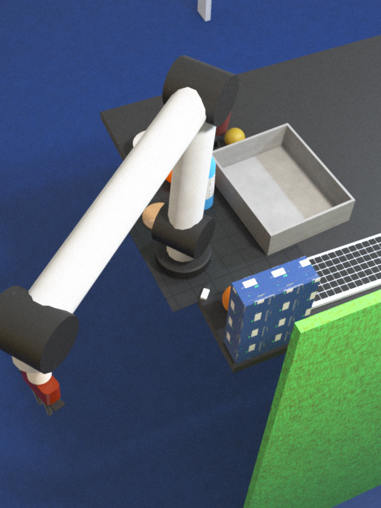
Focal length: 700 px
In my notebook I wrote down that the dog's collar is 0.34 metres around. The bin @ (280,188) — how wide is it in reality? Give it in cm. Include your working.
Distance from the camera ≈ 179.1 cm
Opposite edges: (239, 216), (318, 158)
Span in pixels = √((318 - 239)² + (216 - 158)²) = 98 px
Real span = distance from the camera · span in pixels / focal length = 179.1 · 98 / 700 = 25.1 cm
